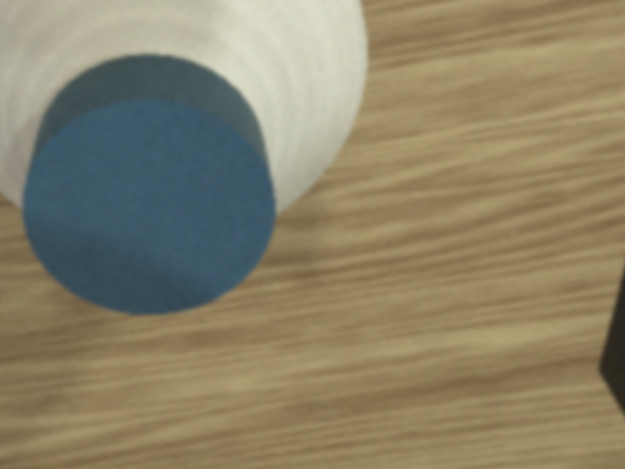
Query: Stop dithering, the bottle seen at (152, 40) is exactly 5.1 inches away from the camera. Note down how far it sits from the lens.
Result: 5.1 inches
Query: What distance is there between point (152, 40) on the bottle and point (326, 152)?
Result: around 1.8 inches
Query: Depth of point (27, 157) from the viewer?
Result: around 5.5 inches
